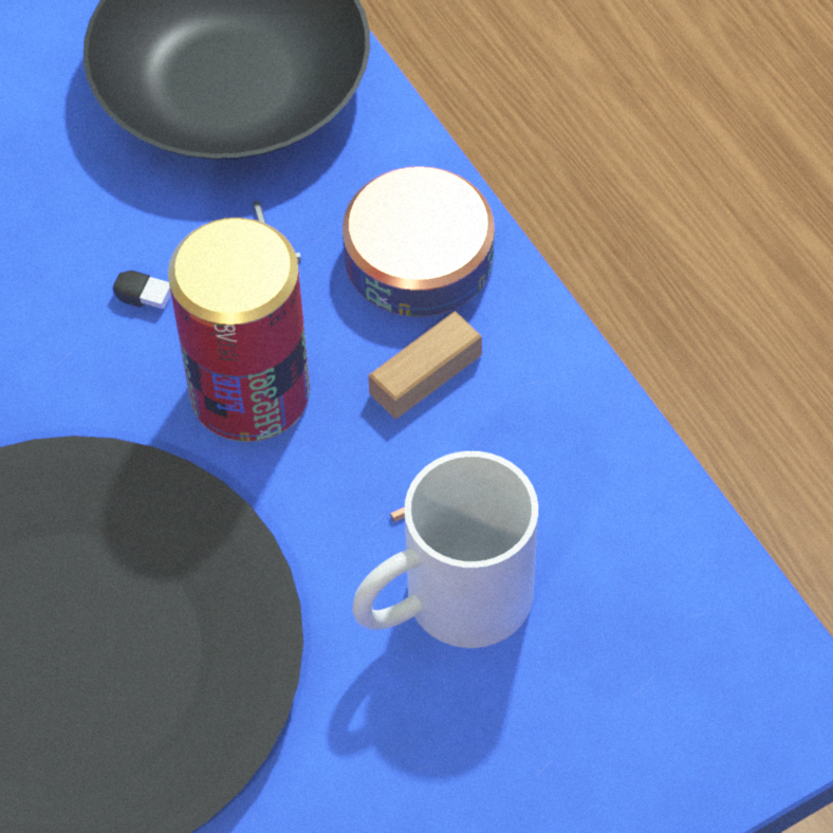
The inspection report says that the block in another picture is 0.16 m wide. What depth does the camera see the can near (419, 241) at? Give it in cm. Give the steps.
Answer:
True size ~ 8.4 cm
Edges: (343, 241), (494, 241)
Apparent size = 494 - 343 = 151 px
Focal length ~ 2410 px
Depth = focal length * true size / apparent size = 2410 * 8.4 / 151 = 134.1 cm
